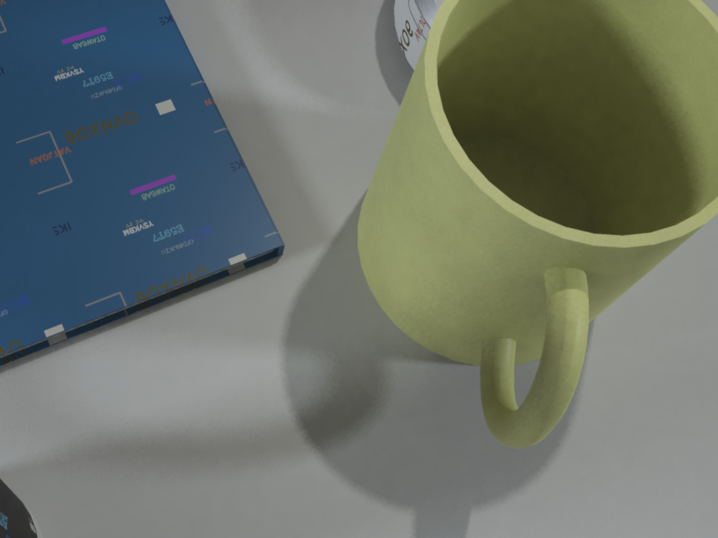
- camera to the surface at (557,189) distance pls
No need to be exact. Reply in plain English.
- The surface at (557,189) is at a depth of 14 inches.
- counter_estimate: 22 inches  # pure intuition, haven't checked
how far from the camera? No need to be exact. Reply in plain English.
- The range from the camera to the surface at (557,189) is 14 inches.
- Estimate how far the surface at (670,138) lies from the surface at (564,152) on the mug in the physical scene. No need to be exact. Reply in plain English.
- Going straight from the surface at (564,152) on the mug to the surface at (670,138) covers 2 inches.
